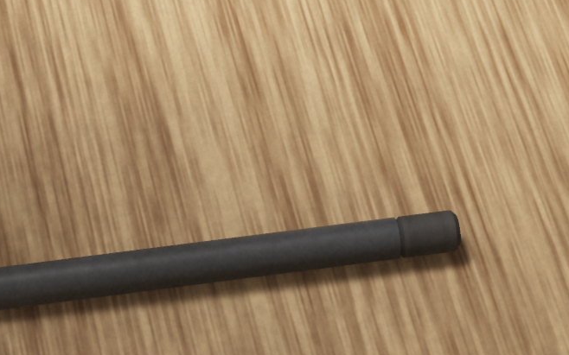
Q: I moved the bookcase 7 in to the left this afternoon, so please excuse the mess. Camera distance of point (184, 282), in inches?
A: 16.4 in
